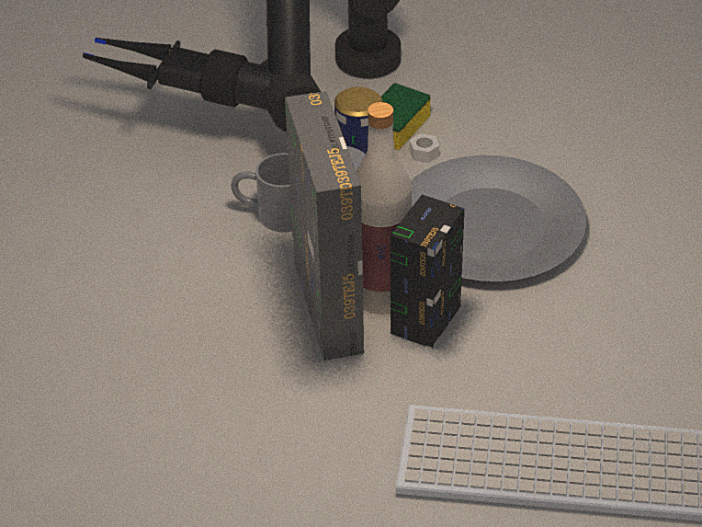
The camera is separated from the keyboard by 1.8 m.
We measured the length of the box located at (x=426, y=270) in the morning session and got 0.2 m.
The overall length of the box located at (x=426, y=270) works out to 0.2 m.
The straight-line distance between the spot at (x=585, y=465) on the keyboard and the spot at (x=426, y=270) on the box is 0.3 m.
